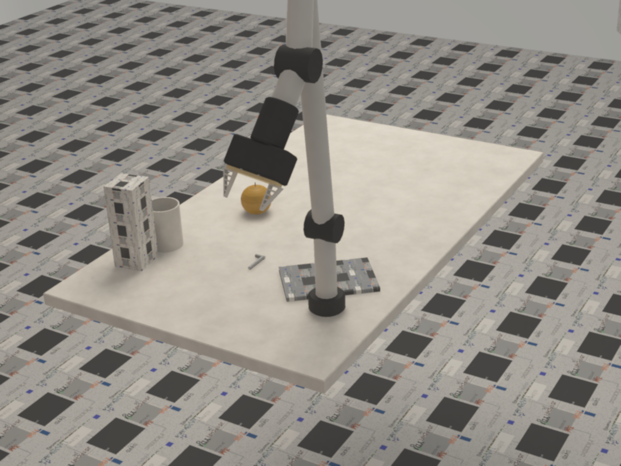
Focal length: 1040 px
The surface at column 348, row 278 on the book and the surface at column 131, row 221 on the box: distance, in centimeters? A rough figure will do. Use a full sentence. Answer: The distance from the surface at column 348, row 278 on the book to the surface at column 131, row 221 on the box is 48 cm.
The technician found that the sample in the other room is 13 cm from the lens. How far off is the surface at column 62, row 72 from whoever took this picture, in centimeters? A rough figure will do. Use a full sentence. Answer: The distance from the camera to the surface at column 62, row 72 is 650 cm.
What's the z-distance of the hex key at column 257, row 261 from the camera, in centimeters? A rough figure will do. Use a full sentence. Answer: The distance from the camera to the hex key at column 257, row 261 is 227 cm.
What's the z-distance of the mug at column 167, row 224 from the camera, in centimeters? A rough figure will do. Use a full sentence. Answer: Along the camera's viewing axis, the mug at column 167, row 224 is 231 cm out.
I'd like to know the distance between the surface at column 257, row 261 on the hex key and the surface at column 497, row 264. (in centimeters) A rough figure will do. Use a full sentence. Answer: Between the surface at column 257, row 261 on the hex key and the surface at column 497, row 264, the distance is 204 cm.
